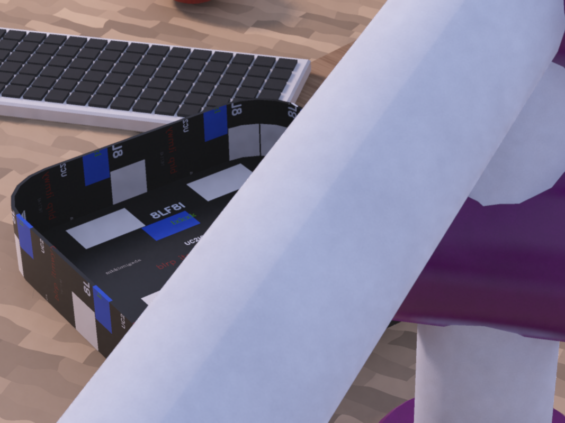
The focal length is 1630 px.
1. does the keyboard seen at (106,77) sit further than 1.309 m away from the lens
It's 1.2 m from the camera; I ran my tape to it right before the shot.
no
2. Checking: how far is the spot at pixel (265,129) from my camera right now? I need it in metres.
roughly 1.115 m
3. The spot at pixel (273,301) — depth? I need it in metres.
roughly 0.501 m
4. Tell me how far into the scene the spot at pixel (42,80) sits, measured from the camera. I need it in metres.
roughly 1.198 m
